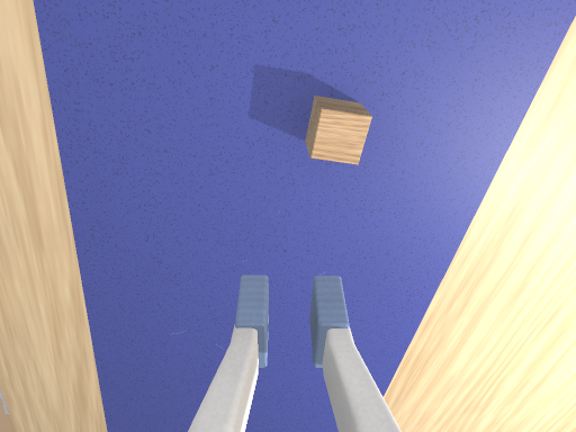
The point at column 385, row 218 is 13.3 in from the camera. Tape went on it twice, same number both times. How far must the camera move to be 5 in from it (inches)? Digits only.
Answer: 8.3
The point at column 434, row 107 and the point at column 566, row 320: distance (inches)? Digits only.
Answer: 13.1
